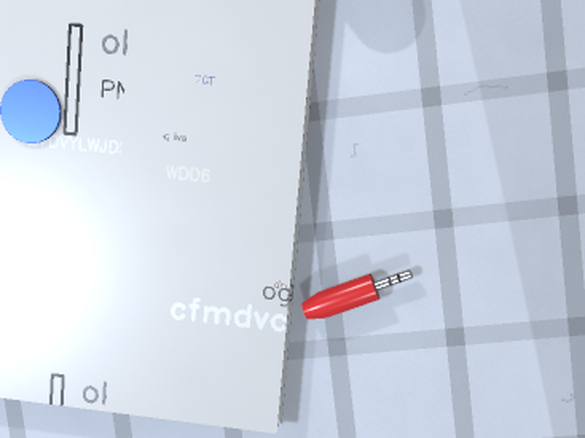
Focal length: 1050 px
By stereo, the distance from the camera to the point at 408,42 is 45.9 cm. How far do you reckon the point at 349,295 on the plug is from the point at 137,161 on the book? approximately 11.1 cm
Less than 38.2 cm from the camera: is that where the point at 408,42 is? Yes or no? no
